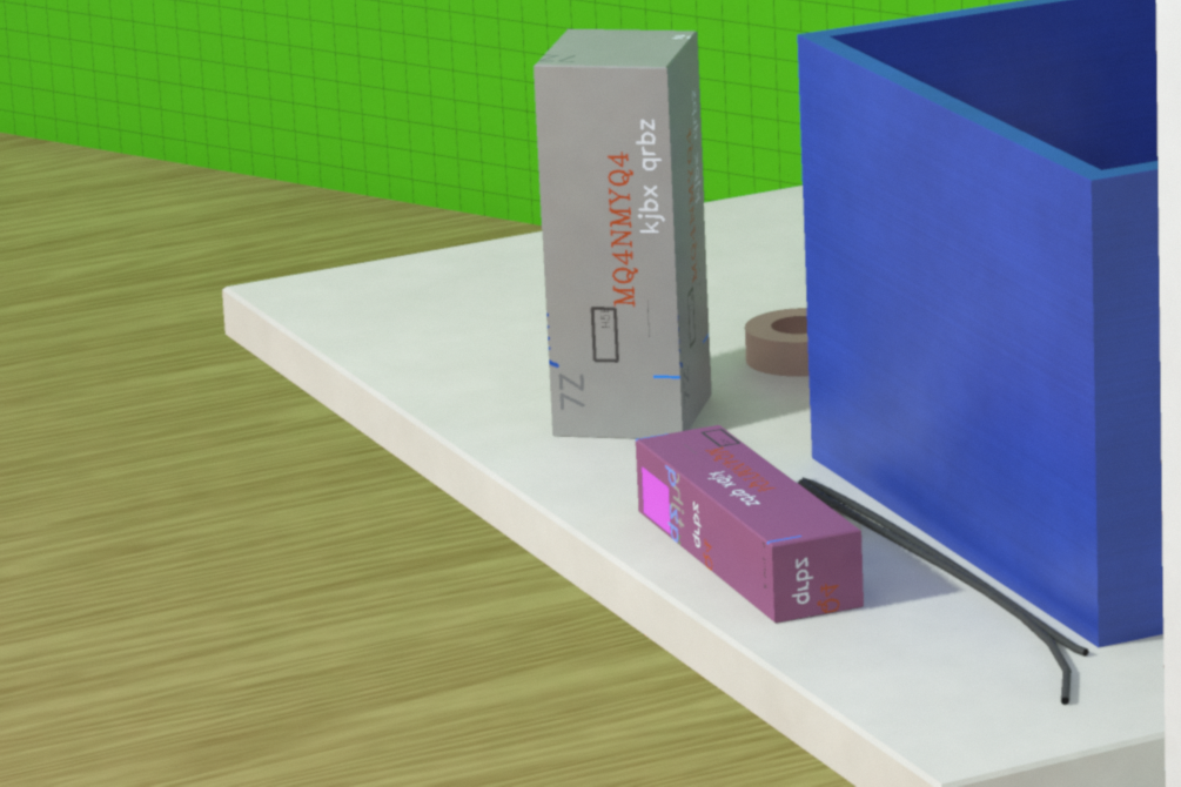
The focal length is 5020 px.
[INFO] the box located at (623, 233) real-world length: 21 cm.
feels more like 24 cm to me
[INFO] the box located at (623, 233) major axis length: 21 cm.
